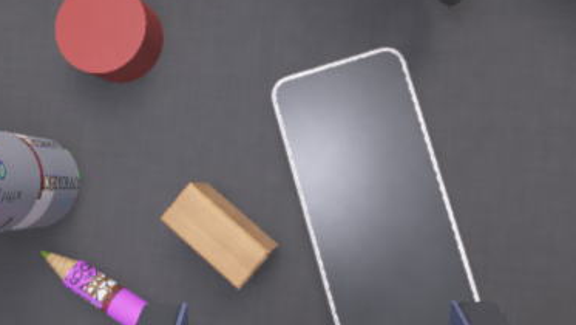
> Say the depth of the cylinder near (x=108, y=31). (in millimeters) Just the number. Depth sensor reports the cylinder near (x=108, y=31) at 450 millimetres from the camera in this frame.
450
